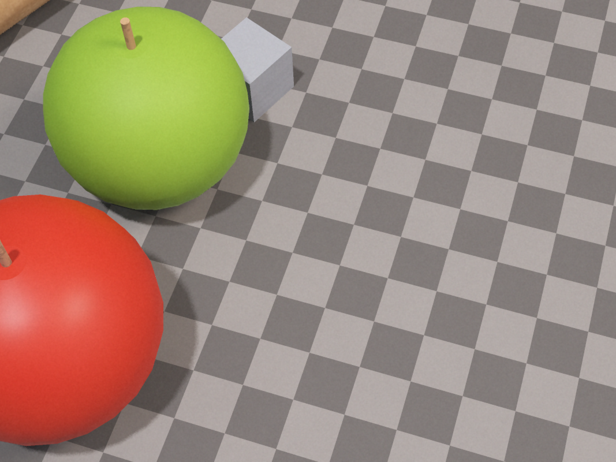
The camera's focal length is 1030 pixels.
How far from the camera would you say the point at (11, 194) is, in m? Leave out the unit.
0.325
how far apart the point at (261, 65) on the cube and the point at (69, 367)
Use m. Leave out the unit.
0.125
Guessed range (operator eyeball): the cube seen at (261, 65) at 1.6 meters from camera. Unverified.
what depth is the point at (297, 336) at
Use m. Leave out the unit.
0.297
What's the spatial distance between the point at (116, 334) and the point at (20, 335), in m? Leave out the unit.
0.023
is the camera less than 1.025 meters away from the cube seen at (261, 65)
yes
